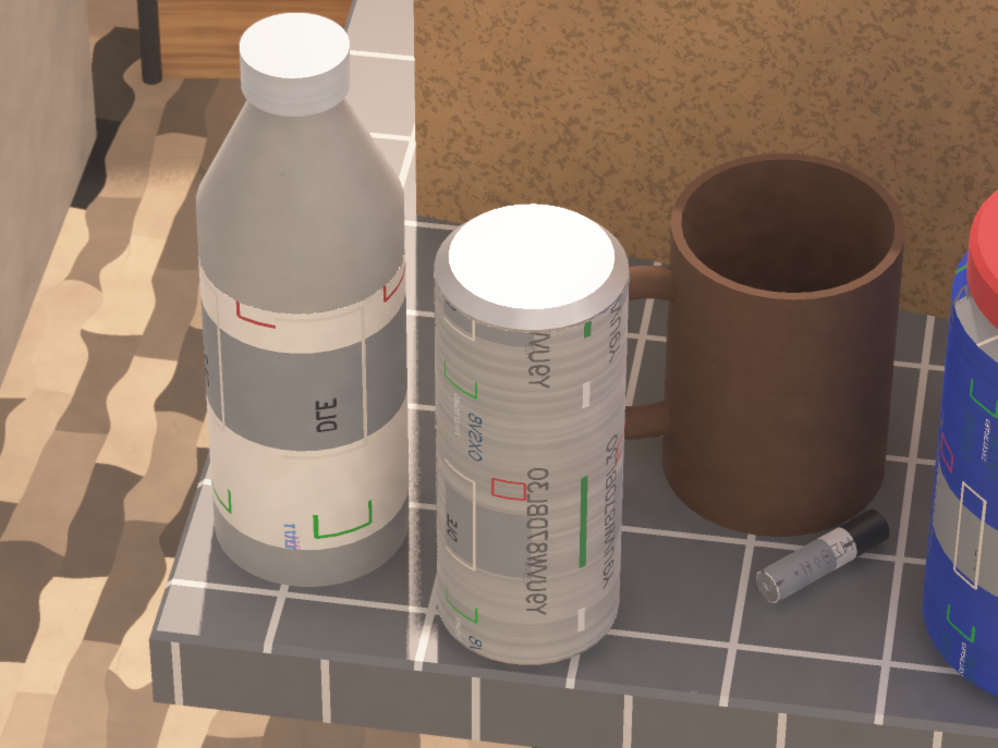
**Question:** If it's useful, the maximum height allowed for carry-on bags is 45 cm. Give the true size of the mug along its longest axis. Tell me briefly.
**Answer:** Roughly 11.3 cm at its longest.

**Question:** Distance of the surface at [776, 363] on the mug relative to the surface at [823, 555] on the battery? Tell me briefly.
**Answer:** Approximately 6.3 cm.

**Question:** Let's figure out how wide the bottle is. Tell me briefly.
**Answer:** Something like 5.8 cm.

